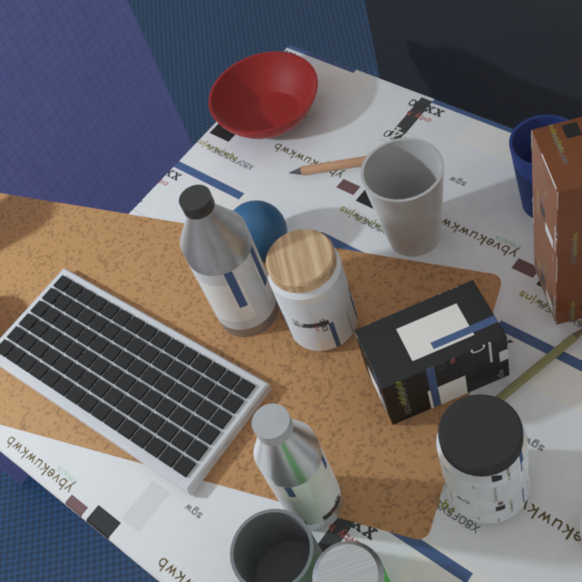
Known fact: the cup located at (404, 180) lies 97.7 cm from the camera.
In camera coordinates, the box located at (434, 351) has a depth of 83.4 cm.
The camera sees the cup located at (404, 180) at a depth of 97.7 cm.
